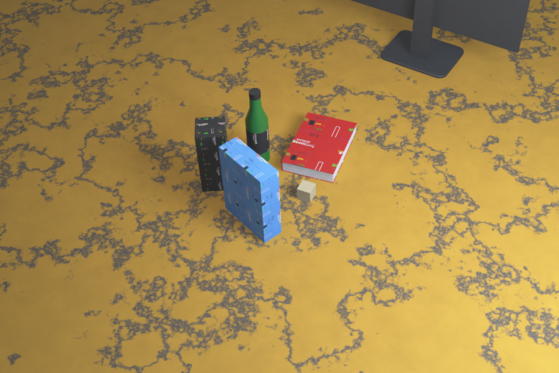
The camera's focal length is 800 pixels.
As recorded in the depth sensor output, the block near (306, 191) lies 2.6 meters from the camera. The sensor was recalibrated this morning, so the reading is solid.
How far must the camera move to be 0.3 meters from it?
2.3 meters
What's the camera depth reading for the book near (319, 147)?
~2.75 meters
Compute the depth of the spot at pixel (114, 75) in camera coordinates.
~3.13 meters
